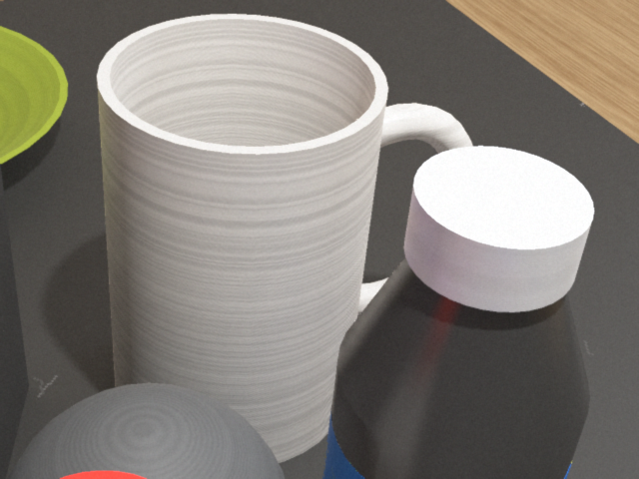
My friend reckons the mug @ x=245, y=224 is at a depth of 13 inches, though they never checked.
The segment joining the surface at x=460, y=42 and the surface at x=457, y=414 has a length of 14.9 inches.
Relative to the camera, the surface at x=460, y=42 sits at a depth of 20.7 inches.
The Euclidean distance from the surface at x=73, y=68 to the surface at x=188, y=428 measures 11.6 inches.
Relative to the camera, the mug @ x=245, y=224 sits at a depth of 9.4 inches.
